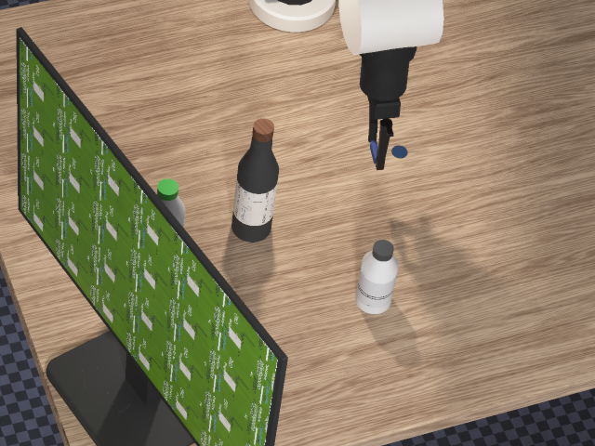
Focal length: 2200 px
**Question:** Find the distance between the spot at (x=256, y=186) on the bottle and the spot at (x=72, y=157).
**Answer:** My estimate is 1.2 ft.

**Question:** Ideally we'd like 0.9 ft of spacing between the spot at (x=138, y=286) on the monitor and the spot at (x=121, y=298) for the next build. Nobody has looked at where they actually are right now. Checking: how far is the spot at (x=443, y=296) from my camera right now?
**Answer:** That's 10.7 ft.

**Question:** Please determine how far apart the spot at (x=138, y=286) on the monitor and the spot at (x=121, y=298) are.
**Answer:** Roughly 0.3 ft.

